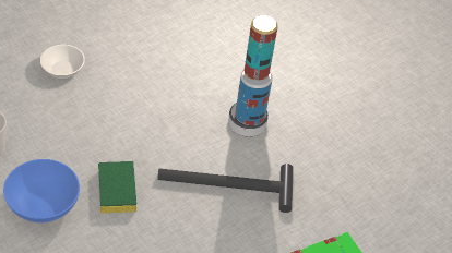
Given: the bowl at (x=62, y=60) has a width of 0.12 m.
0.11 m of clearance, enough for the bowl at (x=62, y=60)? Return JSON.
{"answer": false}
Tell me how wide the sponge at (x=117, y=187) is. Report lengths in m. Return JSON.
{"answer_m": 0.09}
